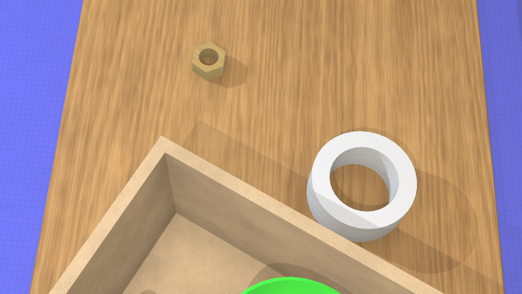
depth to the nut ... 83.7 centimeters
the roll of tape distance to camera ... 76.6 centimeters
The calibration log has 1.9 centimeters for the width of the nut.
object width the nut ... 1.9 centimeters
